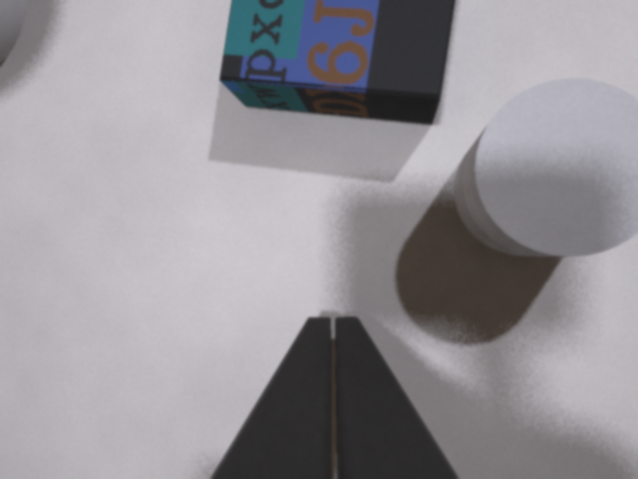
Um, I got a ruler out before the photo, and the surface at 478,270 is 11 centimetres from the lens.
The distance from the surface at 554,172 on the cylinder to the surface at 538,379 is 5.7 centimetres.
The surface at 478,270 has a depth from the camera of 11 centimetres.
